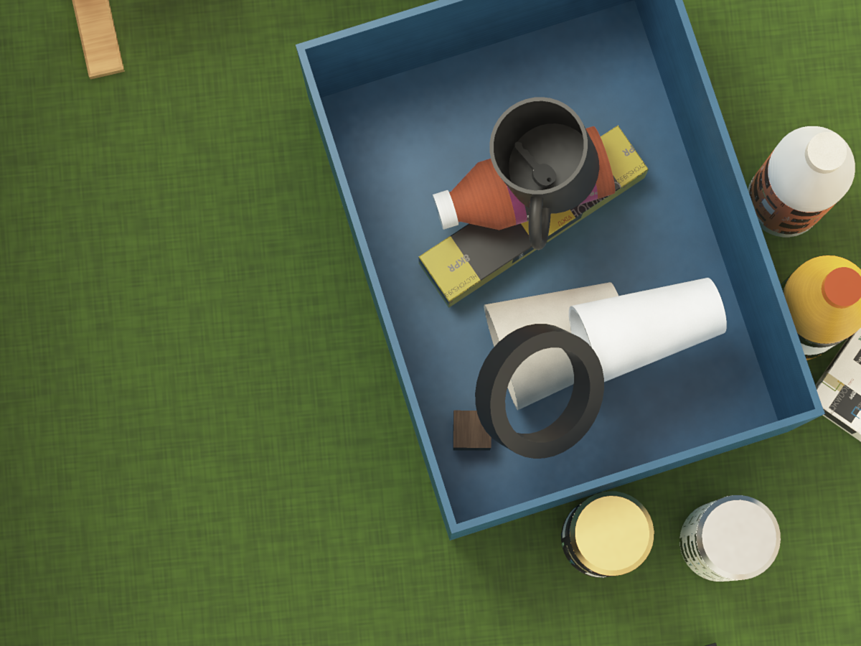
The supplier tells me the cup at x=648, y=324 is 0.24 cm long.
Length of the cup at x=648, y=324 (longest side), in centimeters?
It looks closer to 11 cm, so I'd double-check that 0.24 cm.
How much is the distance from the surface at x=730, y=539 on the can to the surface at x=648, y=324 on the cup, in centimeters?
Approx. 18 cm
